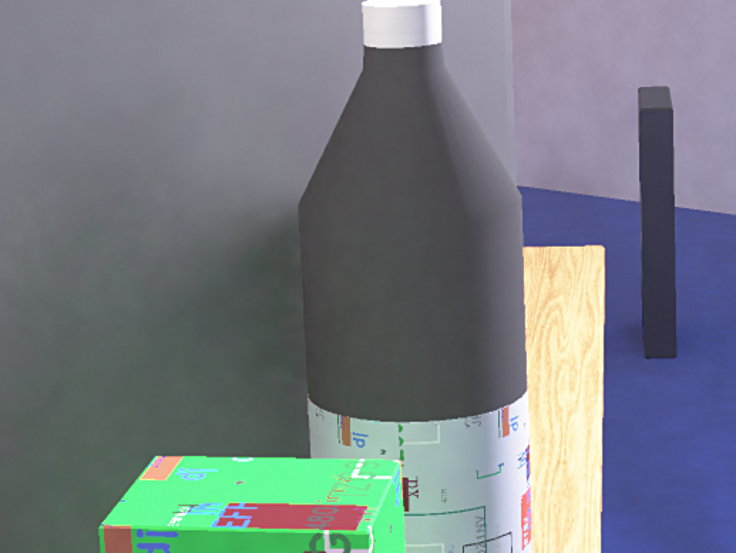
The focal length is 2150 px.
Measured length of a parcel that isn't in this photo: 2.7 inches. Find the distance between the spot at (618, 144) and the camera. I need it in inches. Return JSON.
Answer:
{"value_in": 197.6}
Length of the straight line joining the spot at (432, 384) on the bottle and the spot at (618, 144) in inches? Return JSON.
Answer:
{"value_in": 167.1}
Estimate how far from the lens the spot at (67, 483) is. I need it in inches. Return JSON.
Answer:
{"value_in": 31.8}
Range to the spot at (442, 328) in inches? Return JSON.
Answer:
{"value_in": 32.3}
